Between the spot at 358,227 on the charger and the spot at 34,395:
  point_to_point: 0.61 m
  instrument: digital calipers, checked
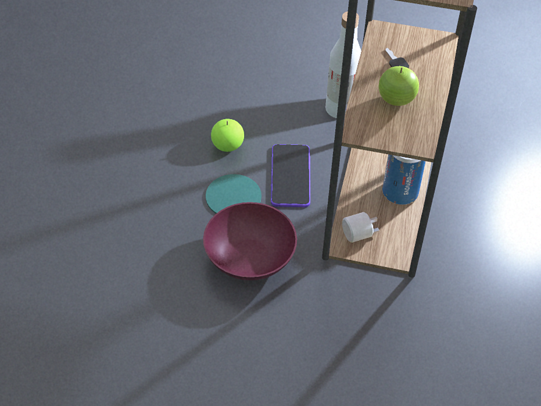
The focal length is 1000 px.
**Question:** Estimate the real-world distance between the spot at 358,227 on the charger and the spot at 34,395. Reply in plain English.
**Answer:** 0.61 m

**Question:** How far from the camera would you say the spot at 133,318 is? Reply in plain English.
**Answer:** The camera is 1.67 m from the spot at 133,318.

